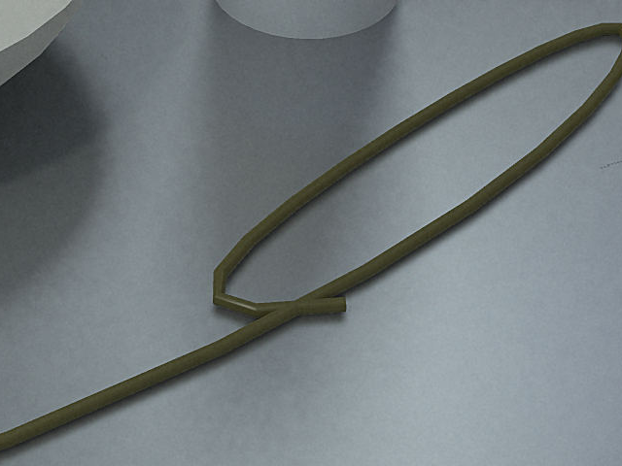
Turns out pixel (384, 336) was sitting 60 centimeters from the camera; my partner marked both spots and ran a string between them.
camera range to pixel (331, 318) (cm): 61
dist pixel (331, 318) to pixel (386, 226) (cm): 5
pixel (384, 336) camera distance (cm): 60
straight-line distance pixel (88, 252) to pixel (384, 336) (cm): 11
